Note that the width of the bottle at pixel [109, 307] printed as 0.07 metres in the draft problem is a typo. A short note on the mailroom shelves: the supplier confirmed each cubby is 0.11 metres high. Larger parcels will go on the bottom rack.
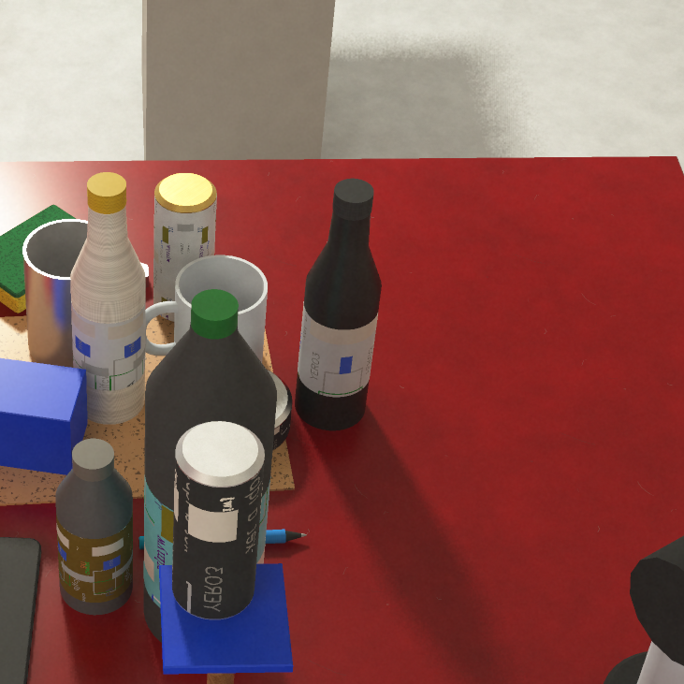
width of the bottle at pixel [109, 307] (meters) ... 0.06
